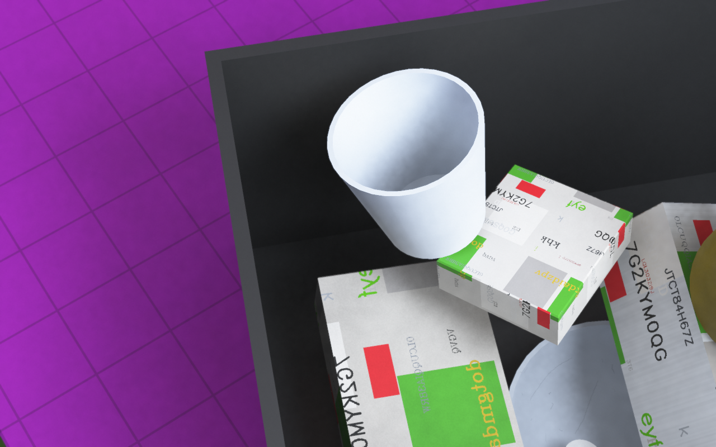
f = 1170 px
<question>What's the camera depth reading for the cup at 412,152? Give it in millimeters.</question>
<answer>672</answer>
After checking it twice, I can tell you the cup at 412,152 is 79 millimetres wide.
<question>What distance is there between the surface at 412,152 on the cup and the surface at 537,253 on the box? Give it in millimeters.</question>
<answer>92</answer>
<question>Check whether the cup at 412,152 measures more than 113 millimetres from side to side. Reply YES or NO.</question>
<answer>NO.</answer>
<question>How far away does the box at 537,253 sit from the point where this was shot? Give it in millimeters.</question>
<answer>649</answer>
